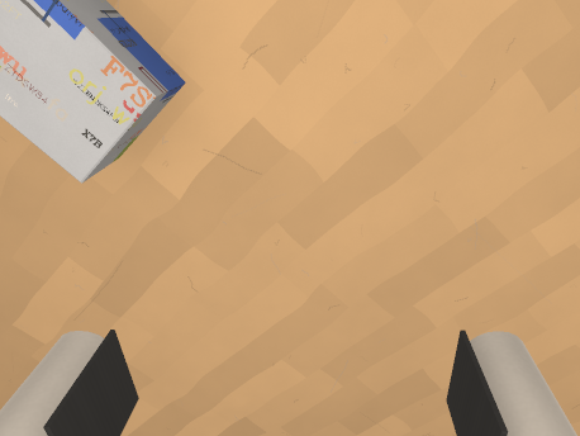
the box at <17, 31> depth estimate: 7 inches
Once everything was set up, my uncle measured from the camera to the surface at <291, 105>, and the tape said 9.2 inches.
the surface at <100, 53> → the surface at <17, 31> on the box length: 1.4 inches
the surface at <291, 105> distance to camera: 9.2 inches
